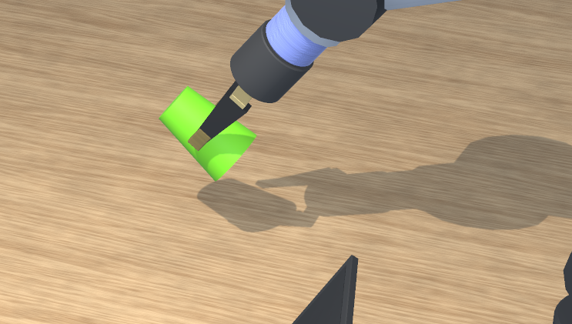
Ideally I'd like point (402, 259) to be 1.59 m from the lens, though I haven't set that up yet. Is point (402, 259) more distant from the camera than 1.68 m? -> Yes.
